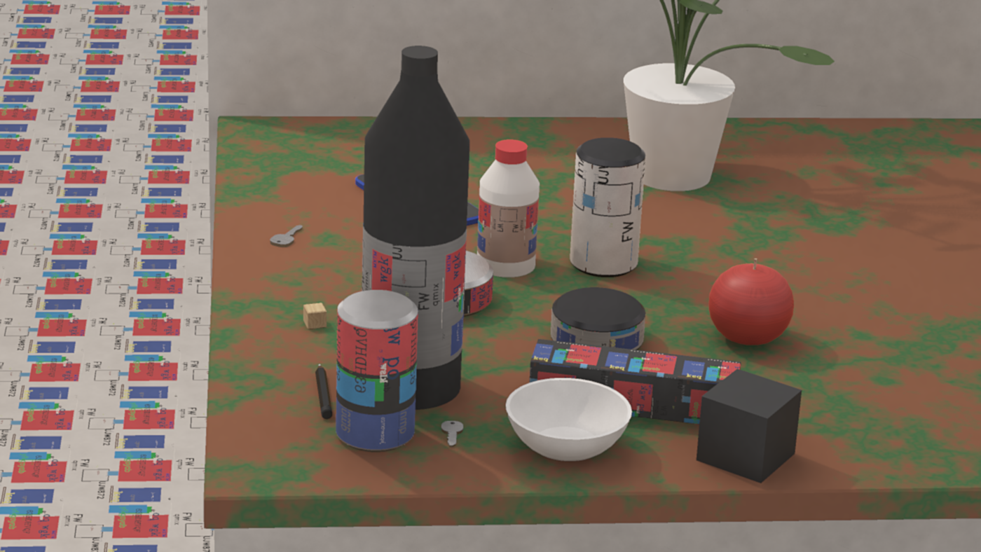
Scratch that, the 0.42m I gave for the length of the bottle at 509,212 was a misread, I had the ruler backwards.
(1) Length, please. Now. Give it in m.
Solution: 0.13
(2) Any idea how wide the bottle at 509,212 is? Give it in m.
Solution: 0.06
